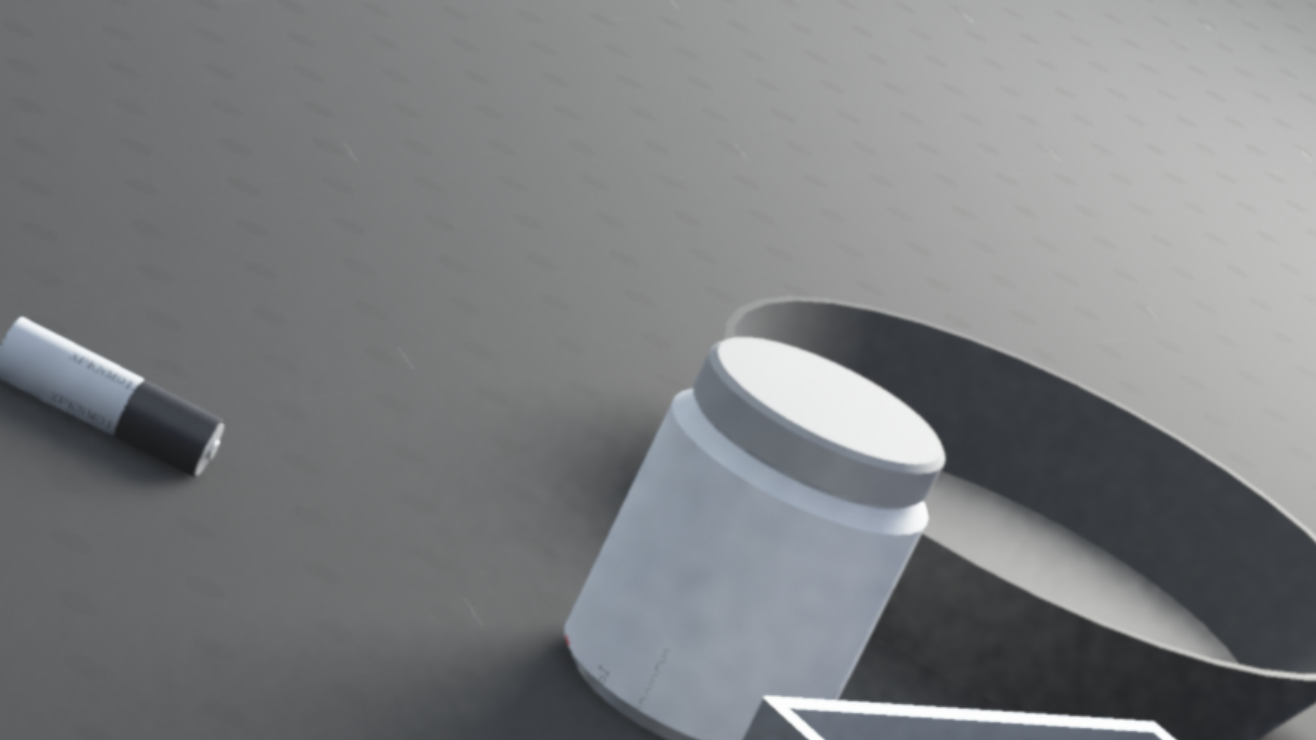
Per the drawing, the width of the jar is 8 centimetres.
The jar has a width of 8 centimetres.
